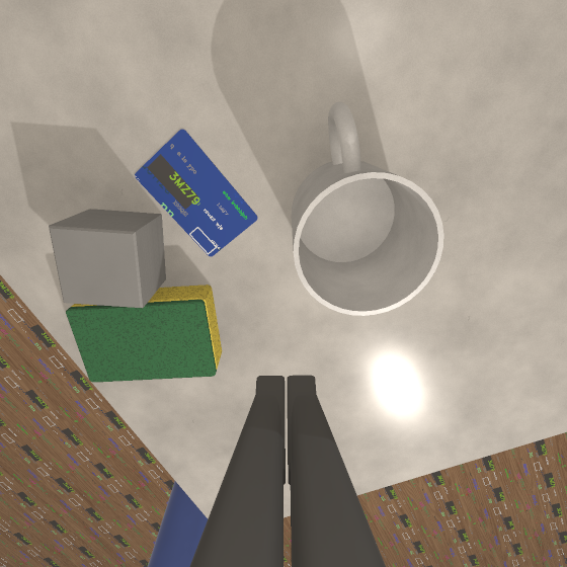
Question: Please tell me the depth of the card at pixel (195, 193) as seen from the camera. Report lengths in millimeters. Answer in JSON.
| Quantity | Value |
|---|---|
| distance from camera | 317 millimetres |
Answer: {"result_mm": 317}

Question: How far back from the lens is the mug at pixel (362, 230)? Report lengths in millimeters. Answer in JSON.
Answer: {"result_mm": 325}

